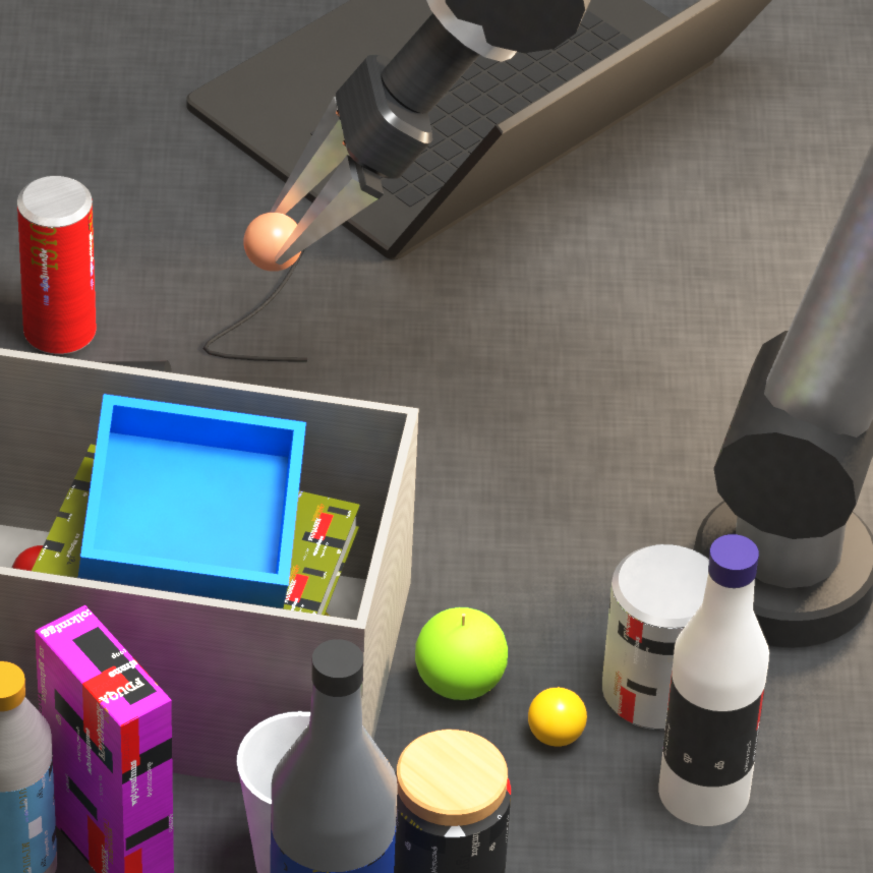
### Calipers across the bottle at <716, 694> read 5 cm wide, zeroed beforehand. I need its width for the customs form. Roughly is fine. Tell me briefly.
Based on your figure, 5 cm.

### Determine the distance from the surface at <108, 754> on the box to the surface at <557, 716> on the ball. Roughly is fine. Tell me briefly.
I get 28 cm.

